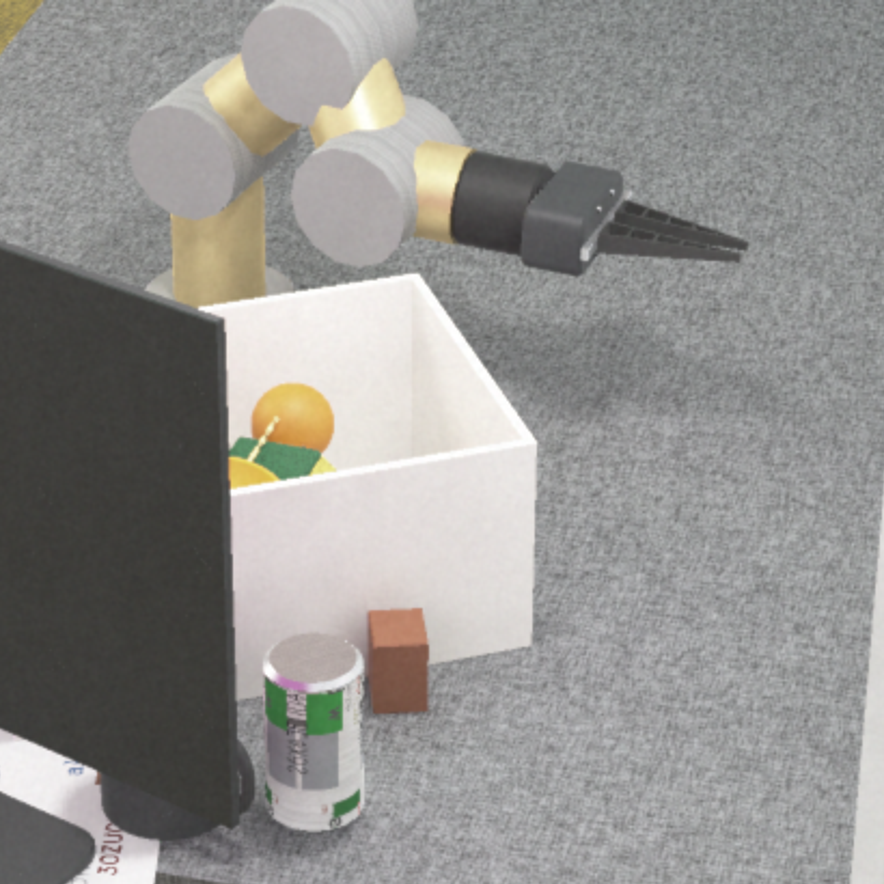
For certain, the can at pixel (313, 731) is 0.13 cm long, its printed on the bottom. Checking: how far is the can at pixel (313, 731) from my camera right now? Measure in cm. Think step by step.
0.13 cm can't be right, so I'll go by the picture.
Physical size ≈ 13.2 cm
Edge pixels: (313, 634), (313, 831)
Size in pixels = 831 − 634 = 197 px
Focal length ≈ 3580 px
Distance = focal length × physical size ÷ size in pixels = 3580 × 13.2 ÷ 197 = 239.9 cm
